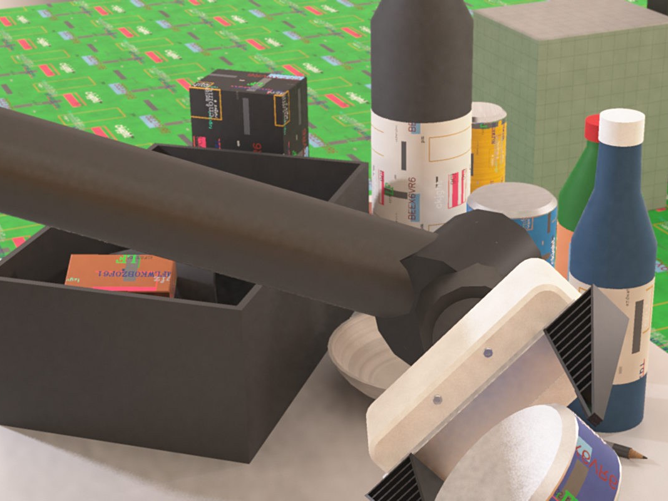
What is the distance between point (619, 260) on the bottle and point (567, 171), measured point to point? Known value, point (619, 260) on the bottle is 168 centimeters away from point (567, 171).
168 centimeters

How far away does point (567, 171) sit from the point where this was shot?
234.5 centimeters

